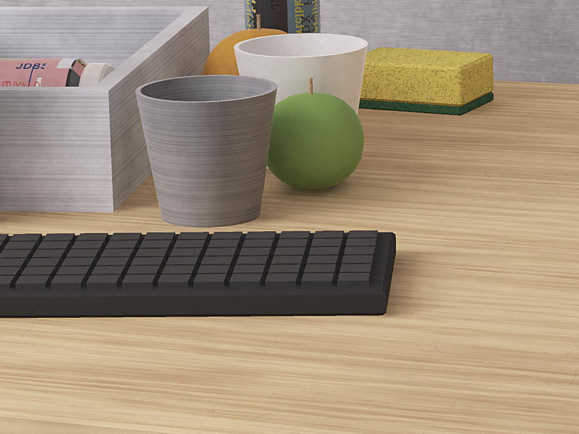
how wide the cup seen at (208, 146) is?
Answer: The physical width of the cup seen at (208, 146) comes out to 7cm.
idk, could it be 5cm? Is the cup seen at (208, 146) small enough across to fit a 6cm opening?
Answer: No
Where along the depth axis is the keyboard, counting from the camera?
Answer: Along the camera's viewing axis, the keyboard is 164cm out.
